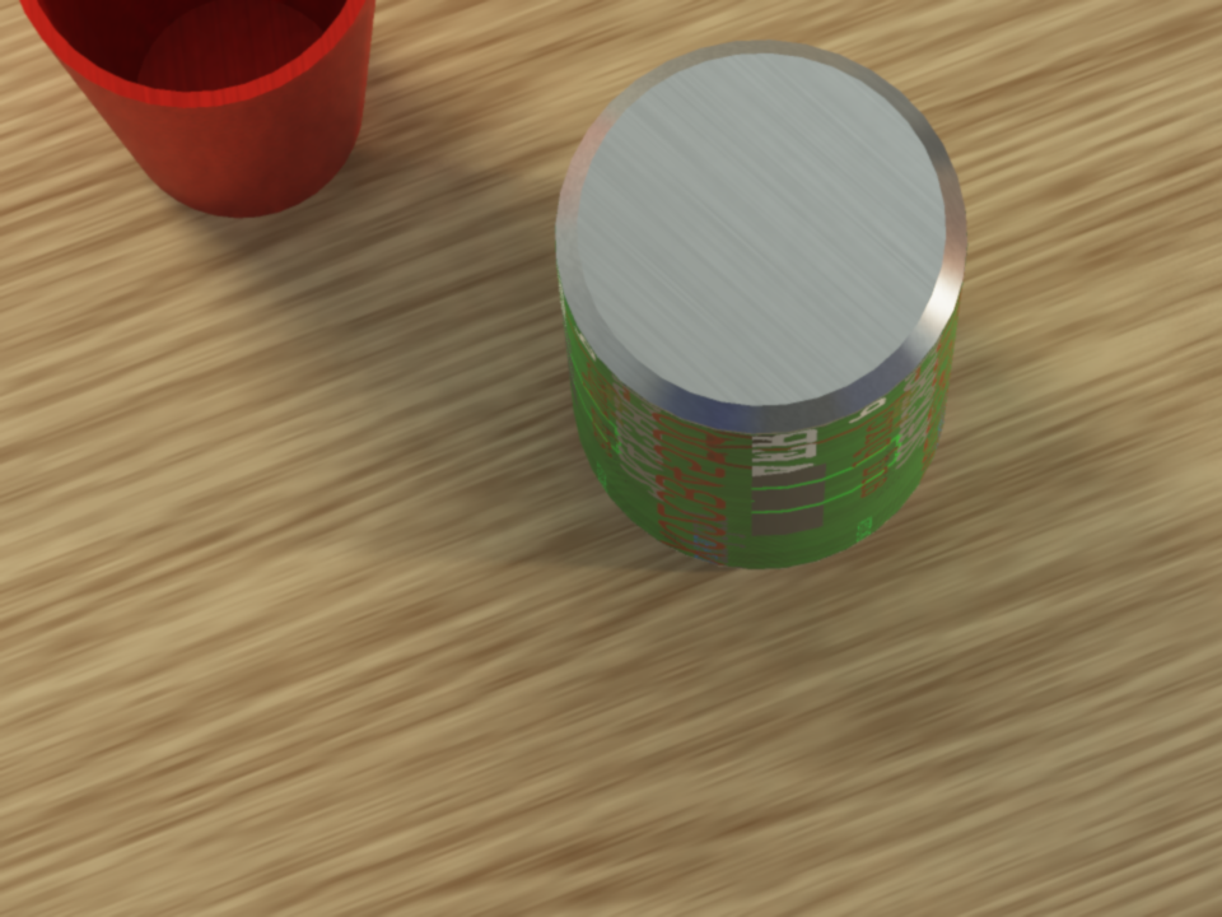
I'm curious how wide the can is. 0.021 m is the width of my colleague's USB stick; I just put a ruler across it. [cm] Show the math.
Distance: about 95.5 cm
Edge pixels: (558, 278), (955, 330)
Apparent size = sqrt((955 - 558)^2 + (330 - 278)^2) = 400 px
Focal length: about 5340 px
Real size = distance * apparent size / focal length = 95.5 * 400 / 5340 = 7.2 cm
